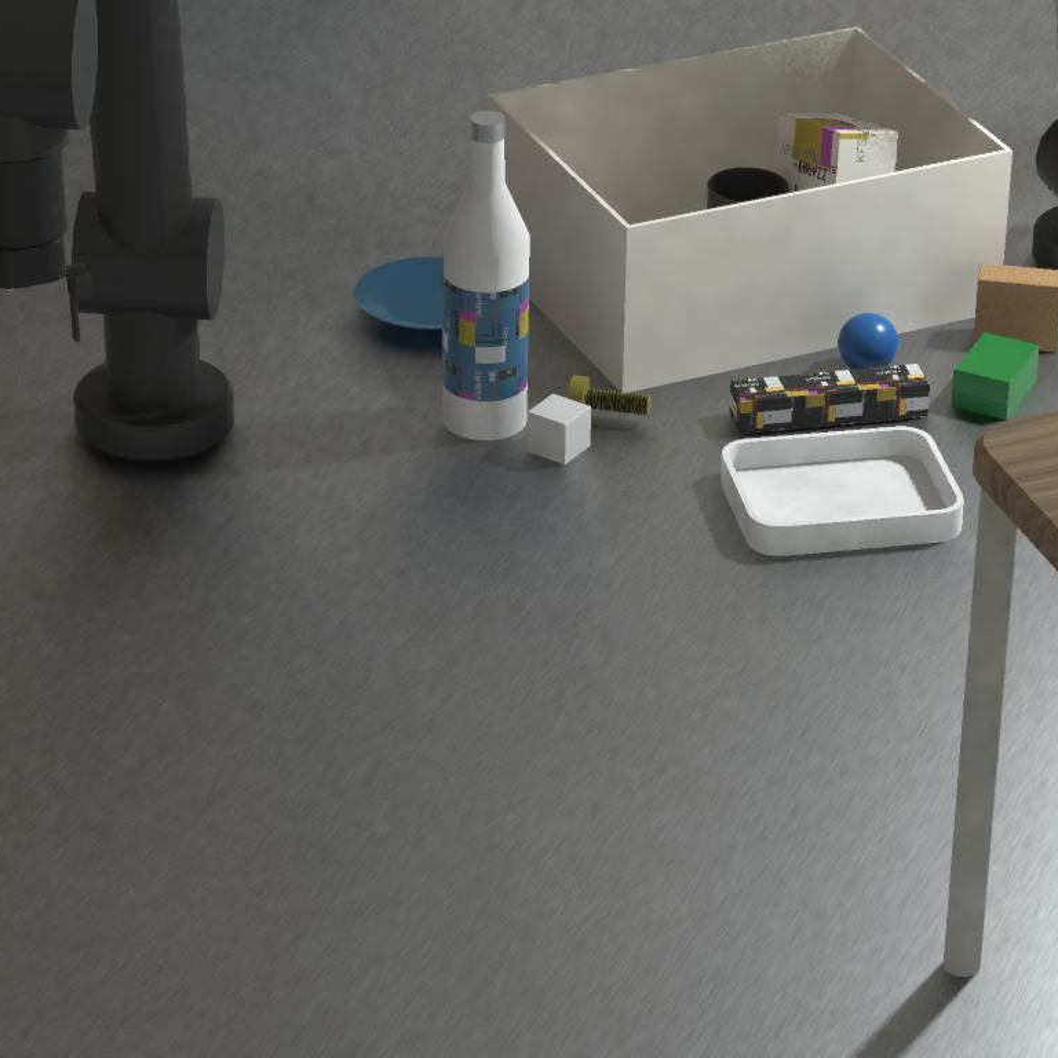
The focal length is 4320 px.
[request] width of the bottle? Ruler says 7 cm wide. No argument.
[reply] 7 cm
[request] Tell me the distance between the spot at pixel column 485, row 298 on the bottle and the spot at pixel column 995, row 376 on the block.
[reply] 45 cm
